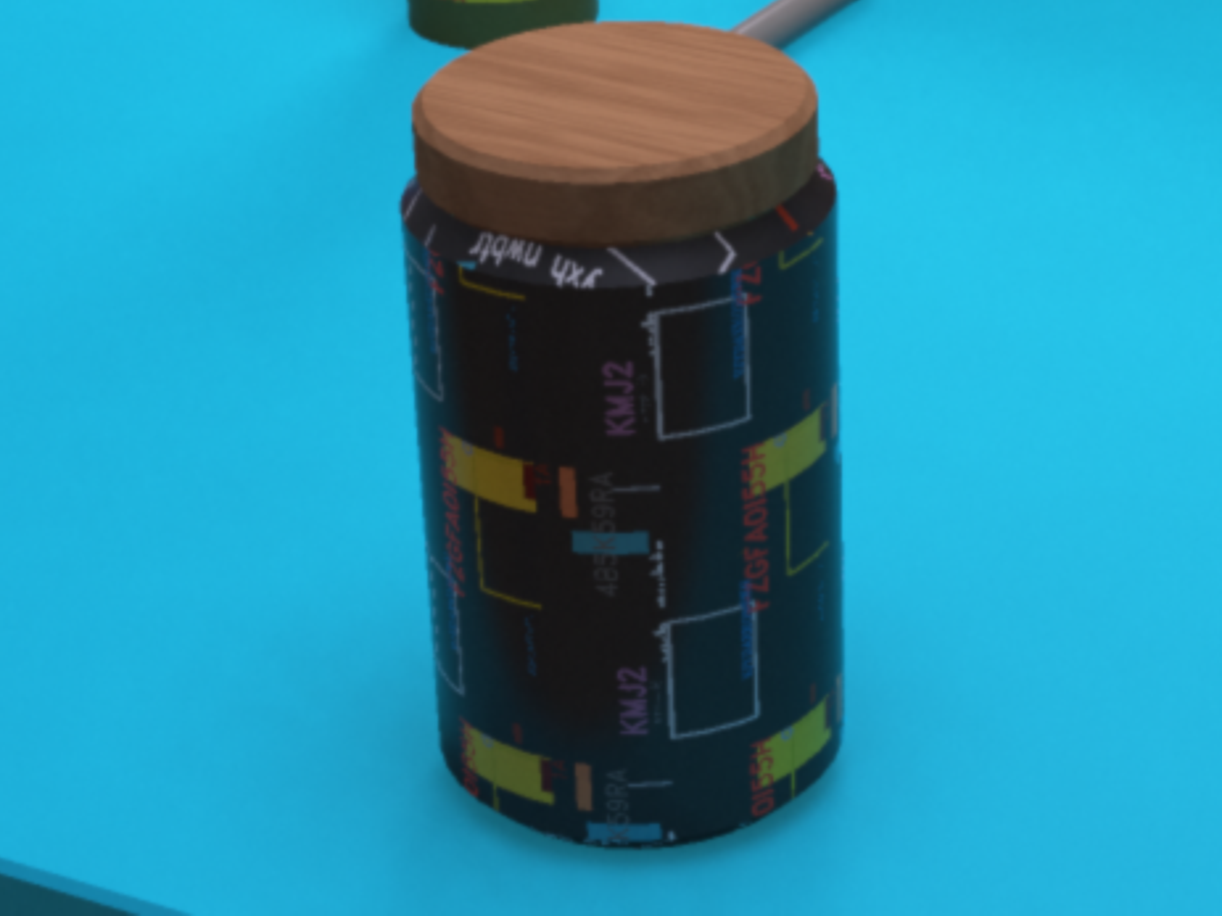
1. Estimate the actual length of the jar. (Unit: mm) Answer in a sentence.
The longest visible dimension of the jar is 153 millimeters.
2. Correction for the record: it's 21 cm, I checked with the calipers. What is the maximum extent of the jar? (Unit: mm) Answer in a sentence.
The overall length of the jar works out to 210 millimeters.
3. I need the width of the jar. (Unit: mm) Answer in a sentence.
The true width of the jar is 106 millimeters.
